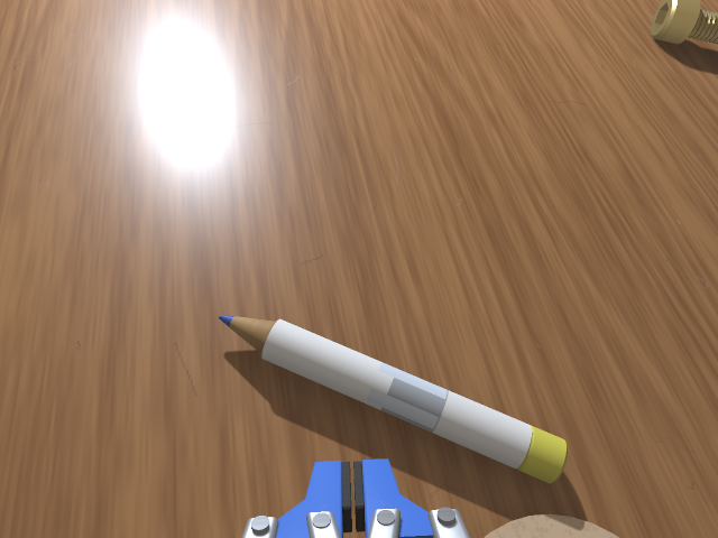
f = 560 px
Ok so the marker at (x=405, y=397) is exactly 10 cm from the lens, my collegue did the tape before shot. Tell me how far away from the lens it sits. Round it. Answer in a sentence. The stated value is 10 cm.
